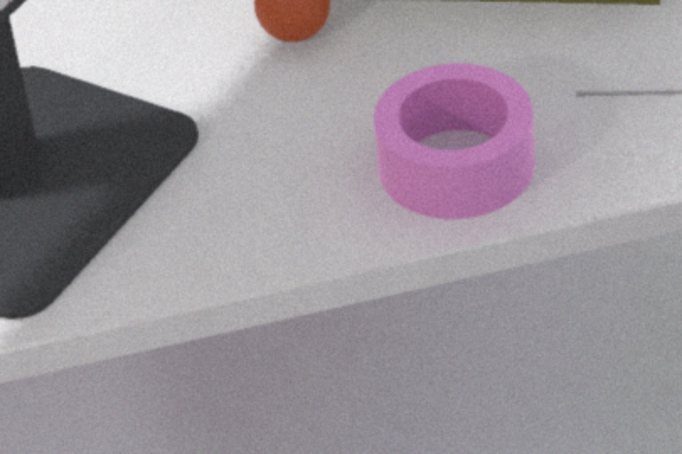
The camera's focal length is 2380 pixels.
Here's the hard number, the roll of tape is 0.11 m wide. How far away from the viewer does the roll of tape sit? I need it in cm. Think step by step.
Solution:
True span ≈ 11.0 cm (given)
Opposite edges: (376, 141), (532, 141)
Span in the image = 532 - 376 = 156 px
Depth = focal length · true span / span in the image = 2380 · 11.0 / 156 = 167.8 cm
